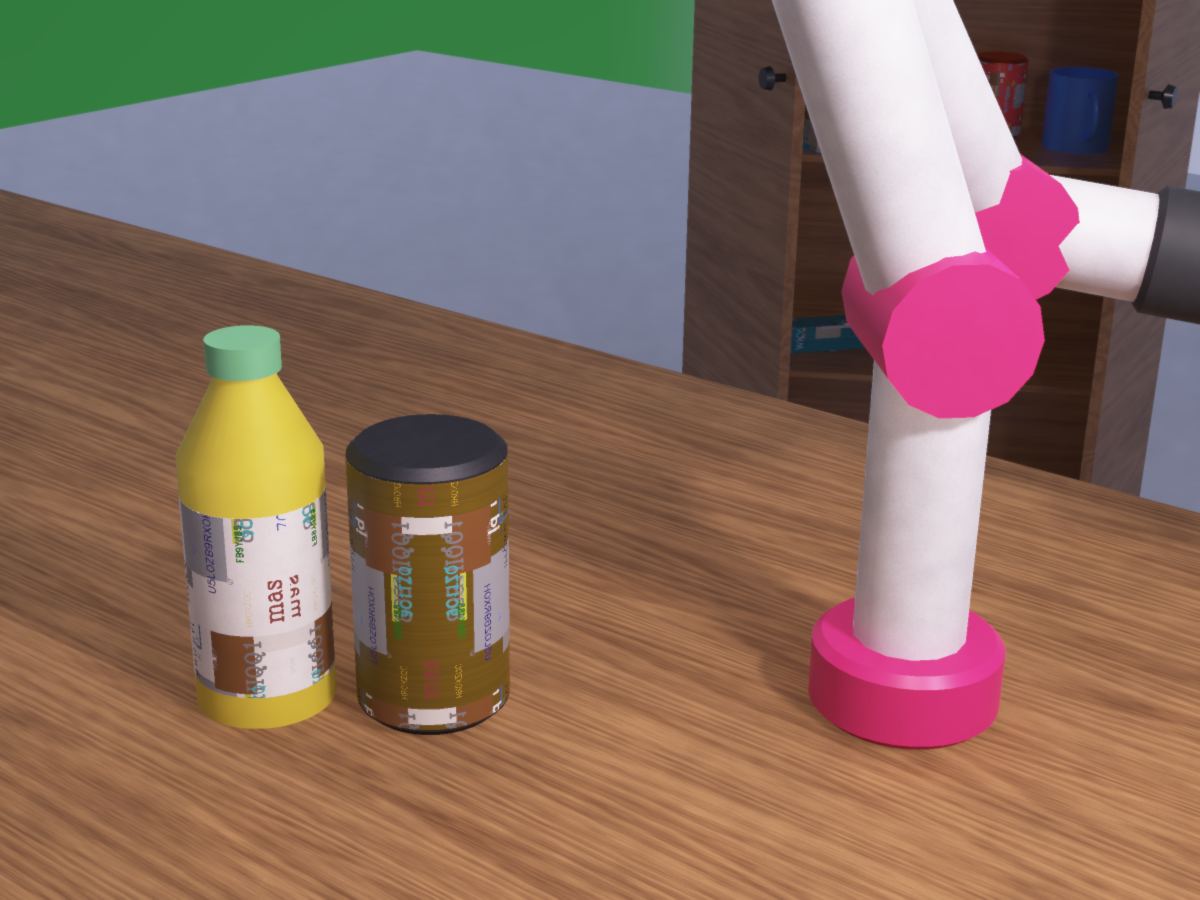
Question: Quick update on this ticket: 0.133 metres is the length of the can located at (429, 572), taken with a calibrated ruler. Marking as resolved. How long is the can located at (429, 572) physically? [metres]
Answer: 0.133 metres

